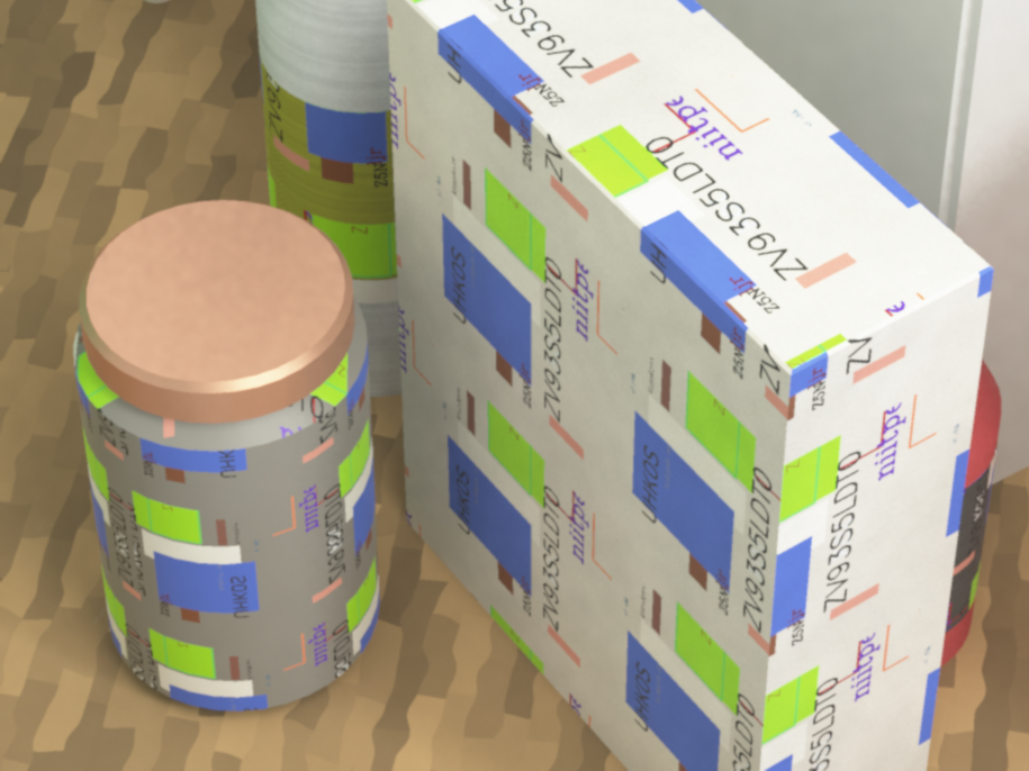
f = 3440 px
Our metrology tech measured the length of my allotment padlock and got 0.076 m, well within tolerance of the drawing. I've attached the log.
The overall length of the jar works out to 0.143 m.
